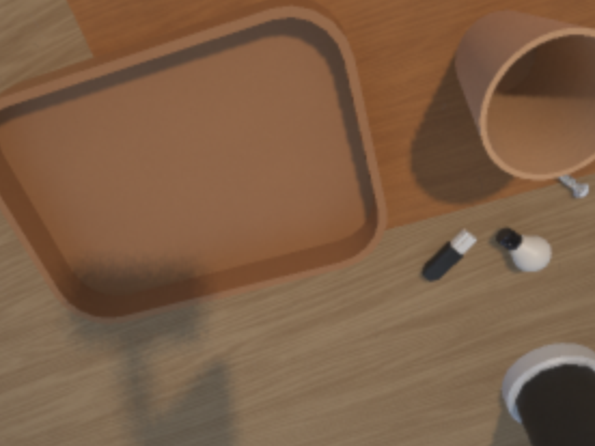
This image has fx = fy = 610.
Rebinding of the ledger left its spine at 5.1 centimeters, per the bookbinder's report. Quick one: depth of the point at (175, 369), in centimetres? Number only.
53.9
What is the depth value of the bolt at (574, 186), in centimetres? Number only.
45.5
